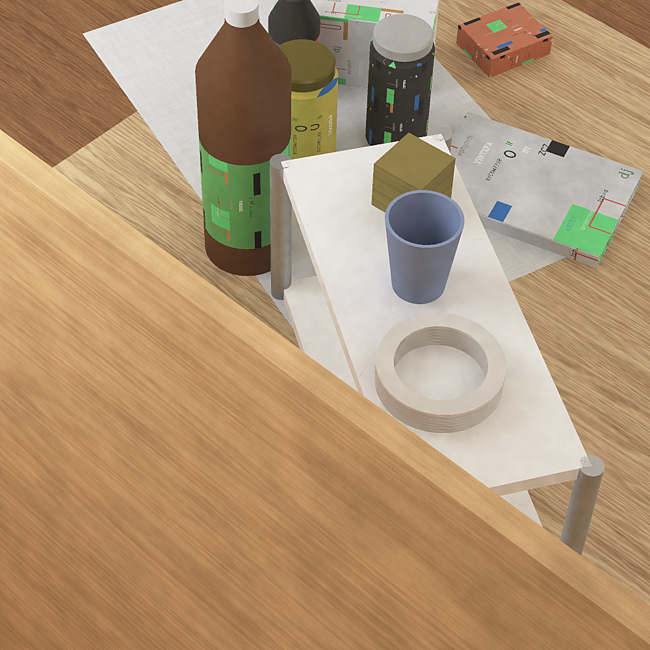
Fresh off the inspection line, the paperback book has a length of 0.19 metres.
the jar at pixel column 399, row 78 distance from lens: 1.64 metres.
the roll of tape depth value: 1.26 metres.
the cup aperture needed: 0.06 metres.
